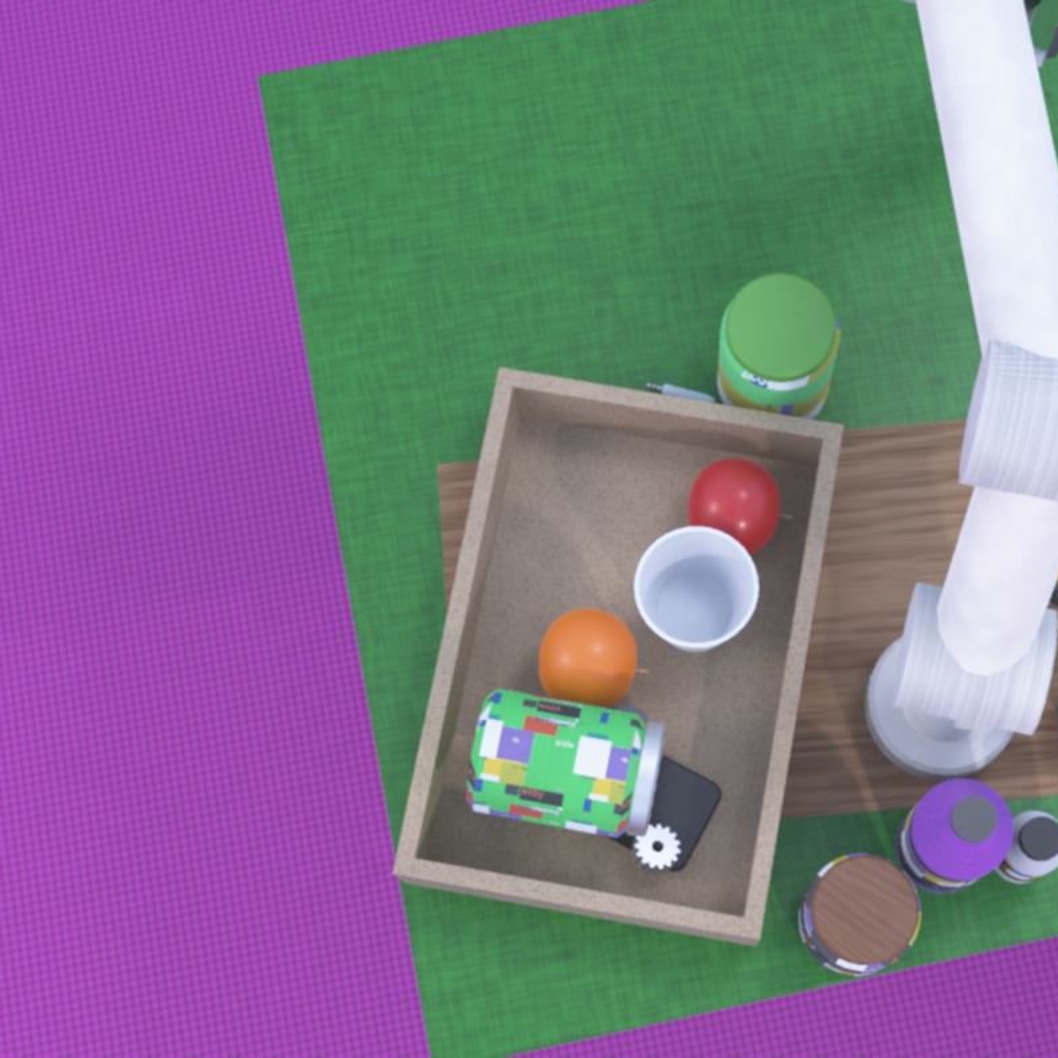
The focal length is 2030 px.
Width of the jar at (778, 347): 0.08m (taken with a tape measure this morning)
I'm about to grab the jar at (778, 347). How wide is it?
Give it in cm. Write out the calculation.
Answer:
True span ≈ 8.0 cm (given)
Answer: 8.0 cm
